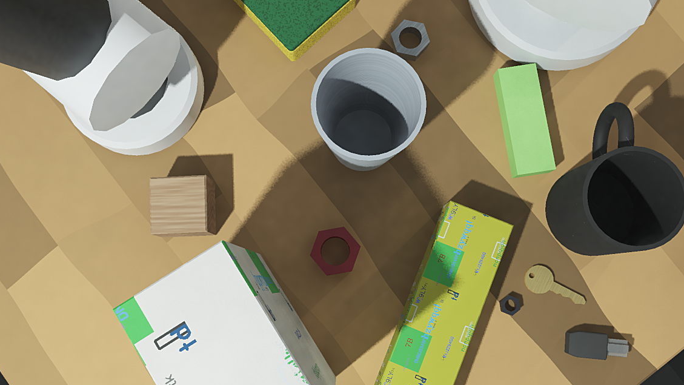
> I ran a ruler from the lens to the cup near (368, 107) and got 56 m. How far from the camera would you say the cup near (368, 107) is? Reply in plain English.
It looks closer to 56 centimeters, so I'd double-check that 56 m.
